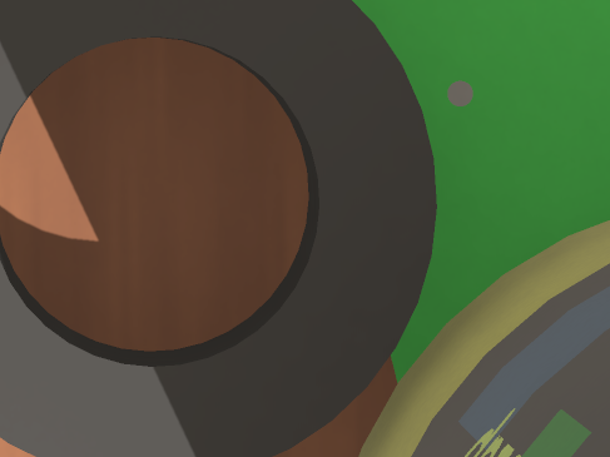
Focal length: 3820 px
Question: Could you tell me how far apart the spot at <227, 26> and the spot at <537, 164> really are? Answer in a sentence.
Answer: My estimate is 4 cm.

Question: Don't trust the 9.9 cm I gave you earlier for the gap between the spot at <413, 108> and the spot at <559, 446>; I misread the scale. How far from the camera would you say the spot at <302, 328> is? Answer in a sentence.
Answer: The depth is 37.1 cm.

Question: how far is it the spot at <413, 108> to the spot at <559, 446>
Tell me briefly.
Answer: About 9.1 cm apart.

